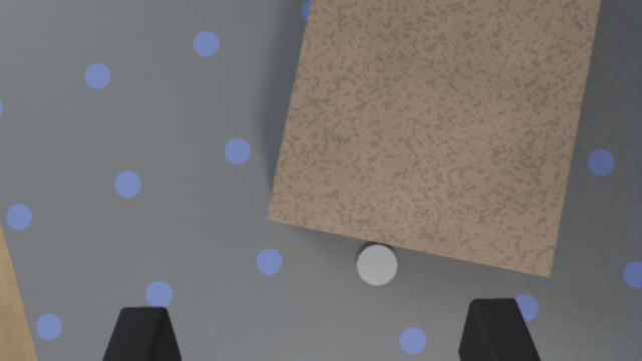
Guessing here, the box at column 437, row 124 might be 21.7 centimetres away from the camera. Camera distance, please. about 21.8 centimetres
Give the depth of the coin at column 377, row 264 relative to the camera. about 25.1 centimetres
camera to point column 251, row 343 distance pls about 25.2 centimetres
